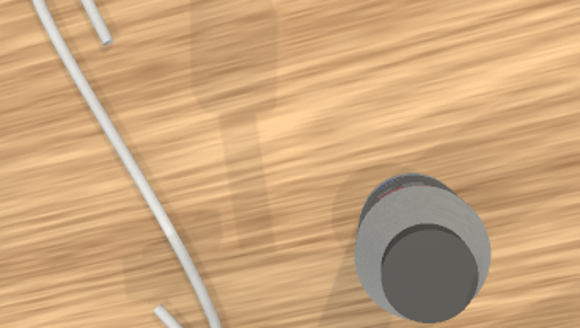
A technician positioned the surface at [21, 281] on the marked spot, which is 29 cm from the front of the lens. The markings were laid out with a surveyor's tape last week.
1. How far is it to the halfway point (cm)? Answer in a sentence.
That would be 14.5 cm.
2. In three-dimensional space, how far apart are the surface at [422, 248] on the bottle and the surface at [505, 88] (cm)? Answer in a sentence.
I get 11.3 cm.
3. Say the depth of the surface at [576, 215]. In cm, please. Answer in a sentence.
The depth is 25.6 cm.
